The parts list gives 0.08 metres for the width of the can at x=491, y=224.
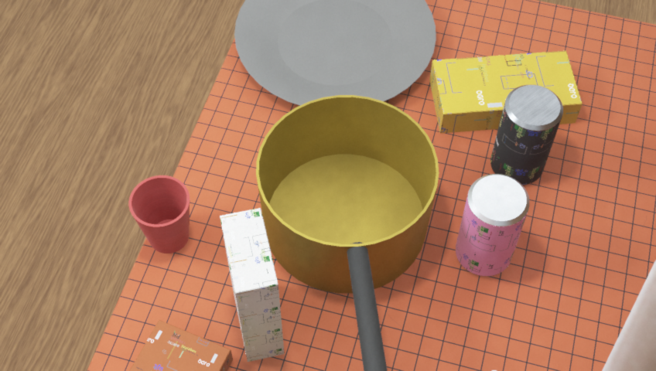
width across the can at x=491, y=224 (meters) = 0.08
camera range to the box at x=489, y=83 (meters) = 1.52
